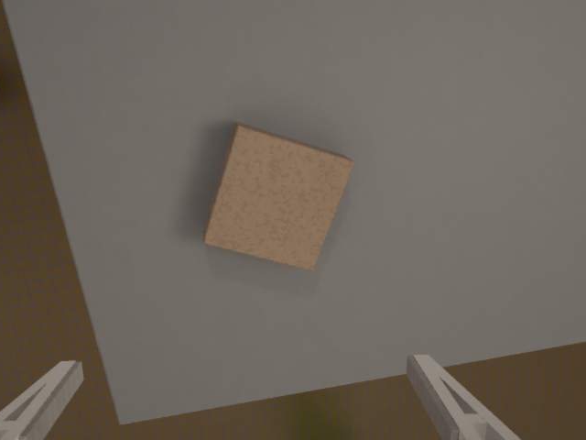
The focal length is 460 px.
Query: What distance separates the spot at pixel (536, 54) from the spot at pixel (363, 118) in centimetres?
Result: 13 cm
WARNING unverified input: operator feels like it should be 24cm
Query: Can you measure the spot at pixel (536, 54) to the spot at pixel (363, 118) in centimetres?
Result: 13 cm
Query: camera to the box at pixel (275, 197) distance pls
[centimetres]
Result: 30.8 cm
